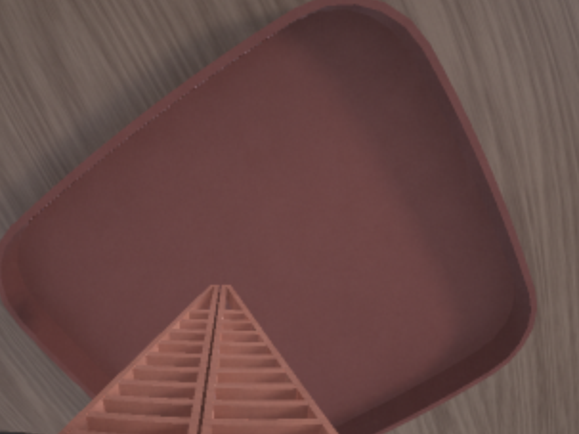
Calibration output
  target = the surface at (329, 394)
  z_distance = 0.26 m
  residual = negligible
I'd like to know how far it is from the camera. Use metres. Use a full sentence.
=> The depth of the surface at (329, 394) is 0.26 m.
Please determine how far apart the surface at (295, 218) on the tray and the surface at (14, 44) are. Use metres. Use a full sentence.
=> The 3D distance between the surface at (295, 218) on the tray and the surface at (14, 44) comes to 0.165 m.
